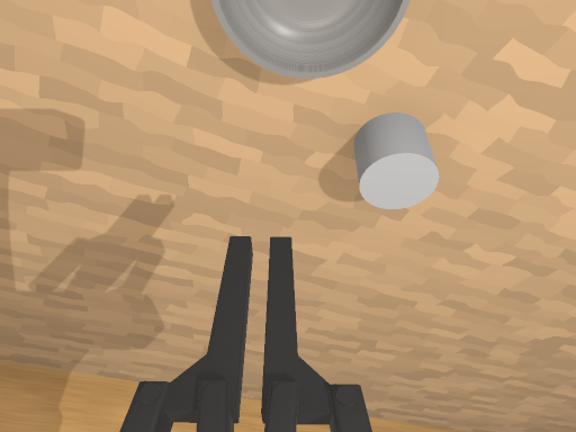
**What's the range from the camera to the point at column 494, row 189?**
289 mm

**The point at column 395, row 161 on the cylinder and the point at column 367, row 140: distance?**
24 mm

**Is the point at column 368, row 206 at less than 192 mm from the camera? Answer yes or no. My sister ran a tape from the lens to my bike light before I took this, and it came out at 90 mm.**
No

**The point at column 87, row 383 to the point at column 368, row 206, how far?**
452 mm

